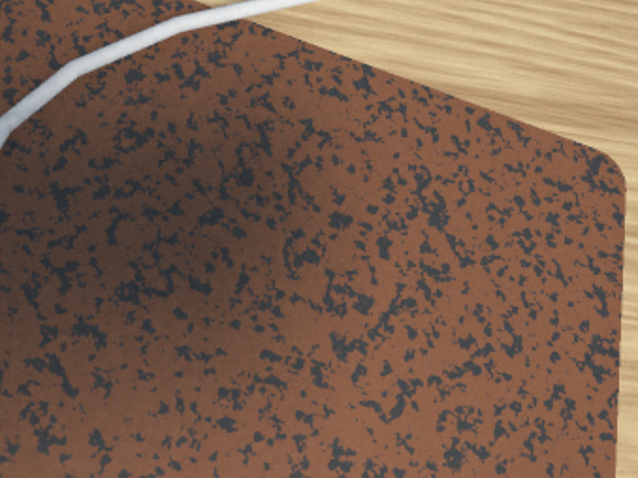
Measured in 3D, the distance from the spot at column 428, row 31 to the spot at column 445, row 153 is 4 centimeters.
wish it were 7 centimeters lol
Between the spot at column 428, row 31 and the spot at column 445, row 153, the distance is 4 centimeters.
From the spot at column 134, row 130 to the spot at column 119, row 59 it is 2 centimeters.
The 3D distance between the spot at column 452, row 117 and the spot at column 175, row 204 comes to 9 centimeters.
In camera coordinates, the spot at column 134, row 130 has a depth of 22 centimeters.
